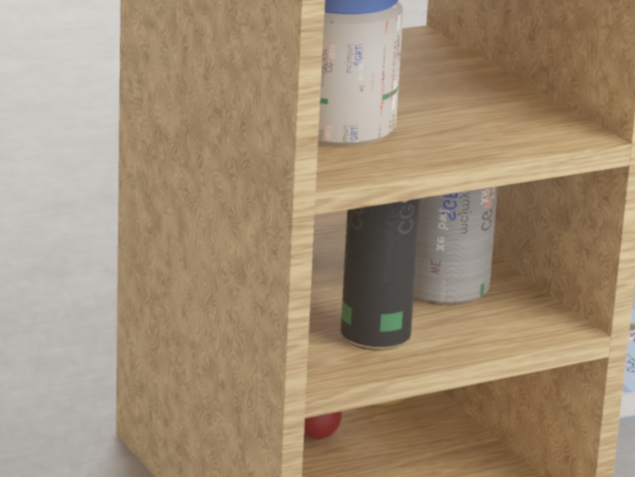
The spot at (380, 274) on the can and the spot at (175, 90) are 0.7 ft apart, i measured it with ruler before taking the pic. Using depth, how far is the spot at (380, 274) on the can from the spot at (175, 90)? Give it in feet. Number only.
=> 0.7
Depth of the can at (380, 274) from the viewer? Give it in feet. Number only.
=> 5.5
